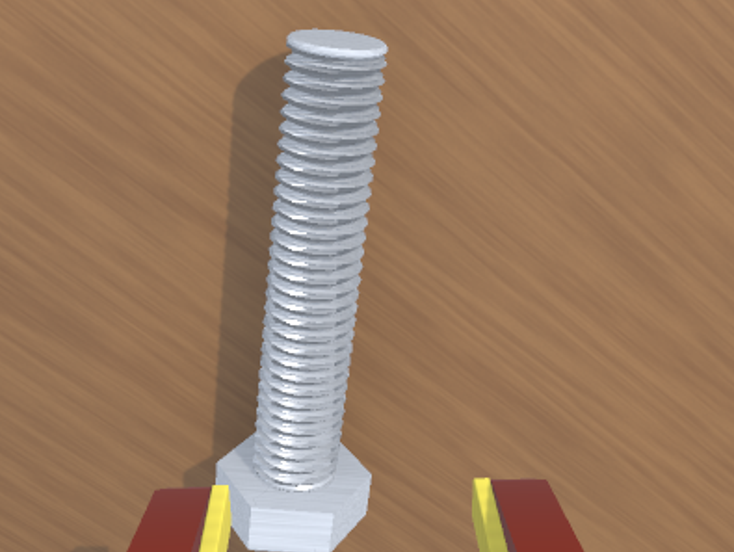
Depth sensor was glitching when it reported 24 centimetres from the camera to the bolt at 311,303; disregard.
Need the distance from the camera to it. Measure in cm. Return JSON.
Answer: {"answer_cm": 20.2}
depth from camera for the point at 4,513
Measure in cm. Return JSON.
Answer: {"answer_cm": 24.9}
